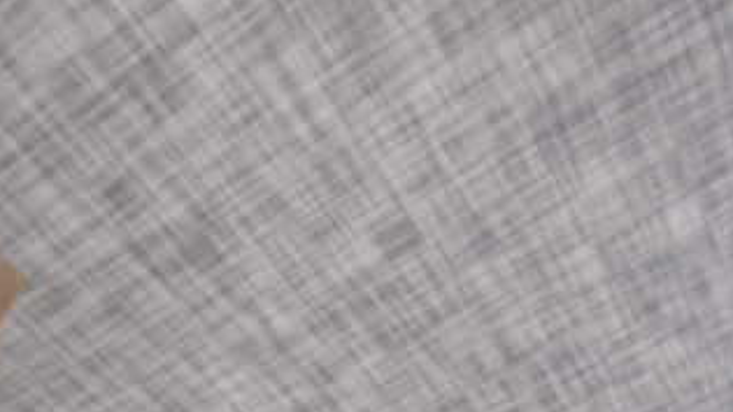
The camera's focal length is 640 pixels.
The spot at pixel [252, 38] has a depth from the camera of 17 cm.
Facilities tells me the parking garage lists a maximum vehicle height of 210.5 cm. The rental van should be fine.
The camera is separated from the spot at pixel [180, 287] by 19.5 cm.
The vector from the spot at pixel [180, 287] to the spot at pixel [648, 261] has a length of 15 cm.
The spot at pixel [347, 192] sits 19.1 cm from the camera.
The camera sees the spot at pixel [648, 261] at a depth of 21.8 cm.
